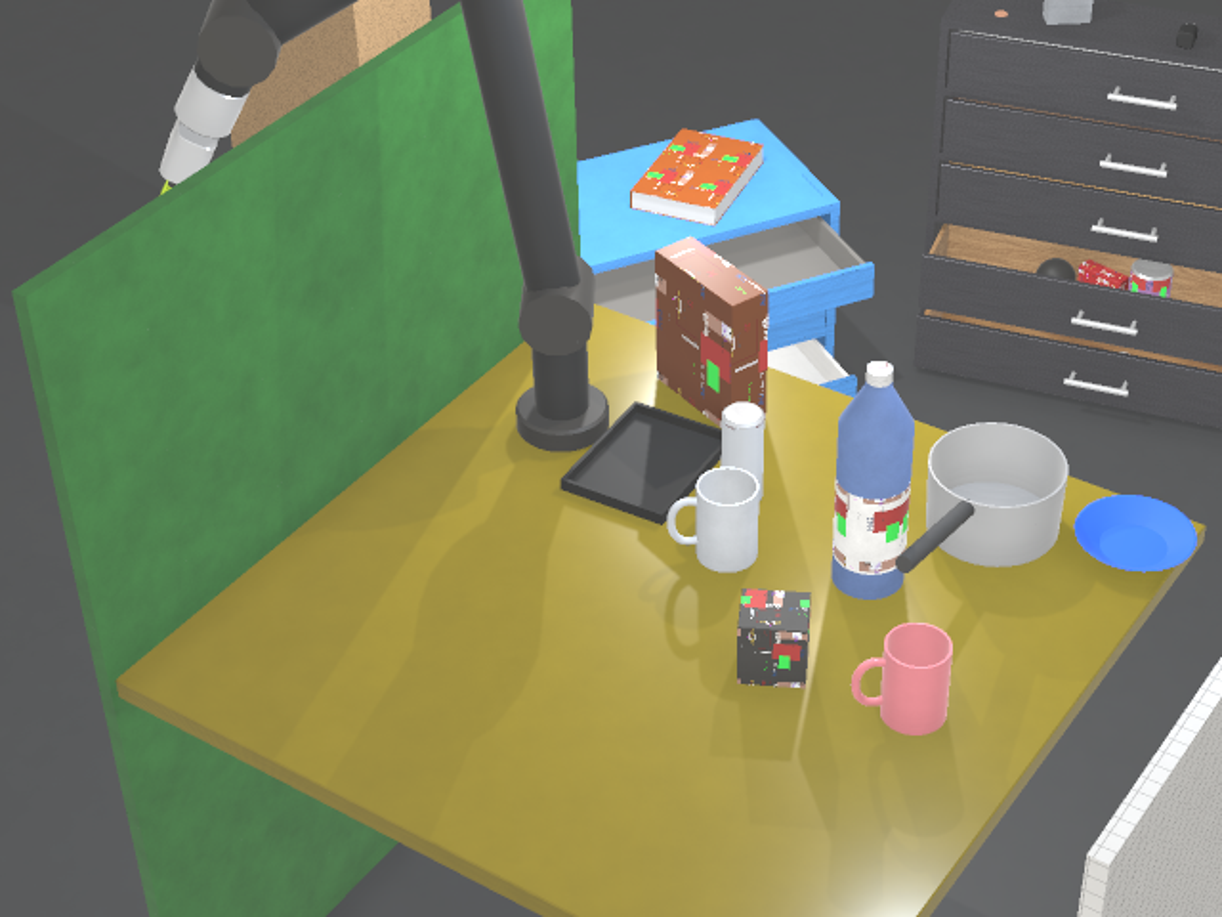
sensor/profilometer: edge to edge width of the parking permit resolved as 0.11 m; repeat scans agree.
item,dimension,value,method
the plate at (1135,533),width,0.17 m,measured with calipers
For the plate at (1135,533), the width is 0.17 m.
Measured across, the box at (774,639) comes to 0.09 m.
